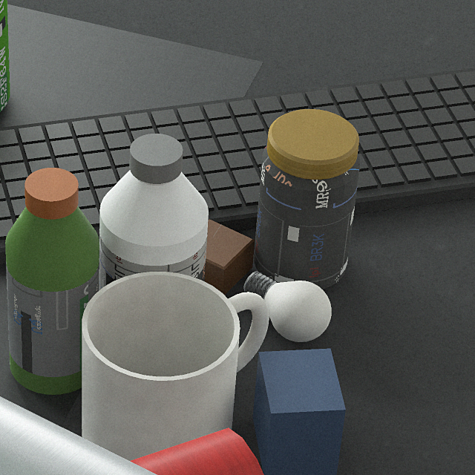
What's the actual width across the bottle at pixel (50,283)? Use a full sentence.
The bottle at pixel (50,283) has a width of 5.3cm.
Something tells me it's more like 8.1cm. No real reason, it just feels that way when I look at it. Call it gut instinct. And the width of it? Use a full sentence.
For the bottle at pixel (50,283), the width is 5.3cm.
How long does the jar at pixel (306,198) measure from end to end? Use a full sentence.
Along its longest axis, the jar at pixel (306,198) measures 10.9cm.
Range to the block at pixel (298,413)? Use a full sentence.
In camera coordinates, the block at pixel (298,413) has a depth of 98.1cm.
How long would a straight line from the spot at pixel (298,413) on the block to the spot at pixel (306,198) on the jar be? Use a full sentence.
Between the spot at pixel (298,413) on the block and the spot at pixel (306,198) on the jar, the distance is 15.5cm.
